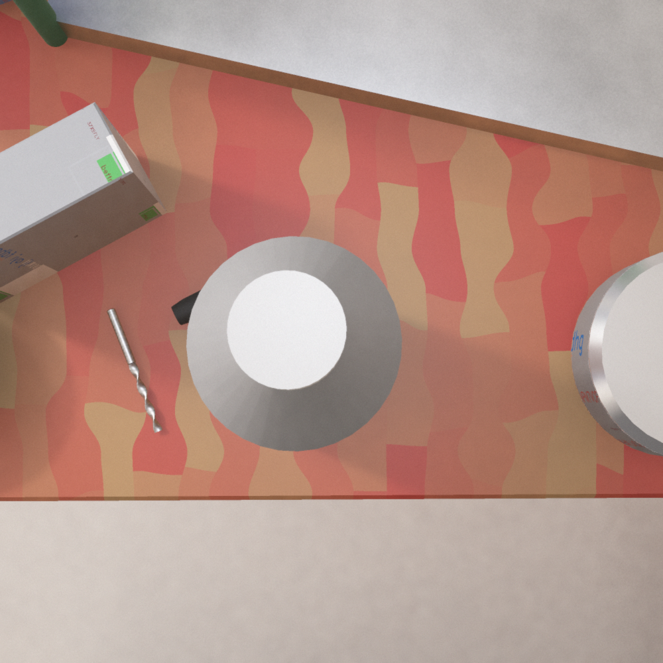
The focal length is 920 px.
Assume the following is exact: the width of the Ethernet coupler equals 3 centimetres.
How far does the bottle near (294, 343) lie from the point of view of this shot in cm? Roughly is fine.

around 23 centimetres

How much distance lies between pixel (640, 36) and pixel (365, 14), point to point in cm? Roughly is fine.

around 12 centimetres

